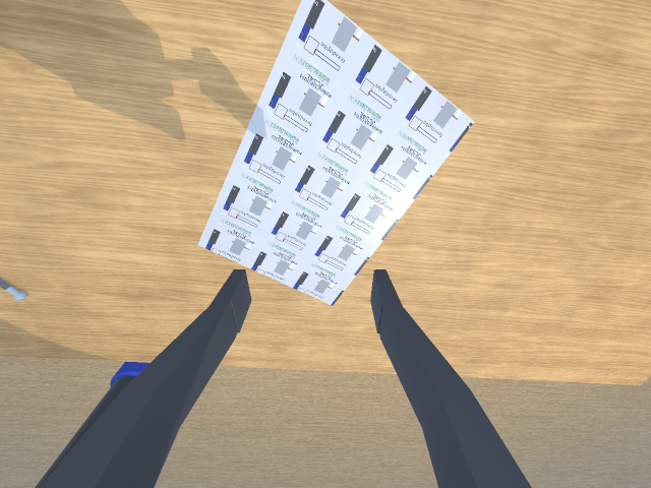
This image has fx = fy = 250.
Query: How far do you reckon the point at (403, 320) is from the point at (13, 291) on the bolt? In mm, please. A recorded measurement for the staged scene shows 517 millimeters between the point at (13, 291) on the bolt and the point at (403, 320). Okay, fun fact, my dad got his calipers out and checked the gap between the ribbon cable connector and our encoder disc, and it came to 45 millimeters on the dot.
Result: 517 millimeters
